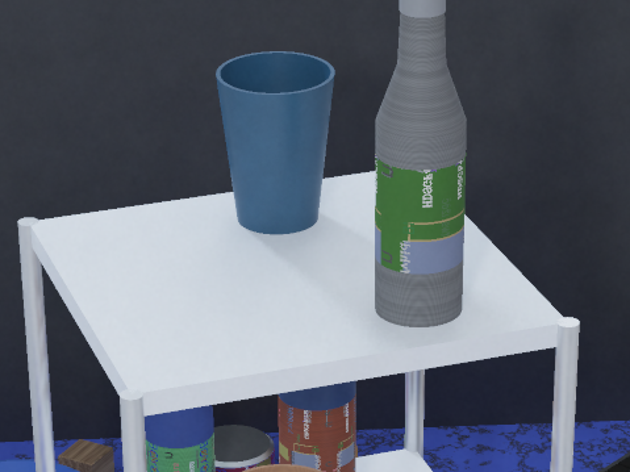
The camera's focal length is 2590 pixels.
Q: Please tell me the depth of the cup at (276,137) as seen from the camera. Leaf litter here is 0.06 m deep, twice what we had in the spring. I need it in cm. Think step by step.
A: True span ≈ 7.1 cm
Opposite edges: (226, 142), (325, 142)
Span in pixels = 325 - 226 = 99 px
Distance = focal length * true span / span in pixels = 2590 * 7.1 / 99 = 185.7 cm
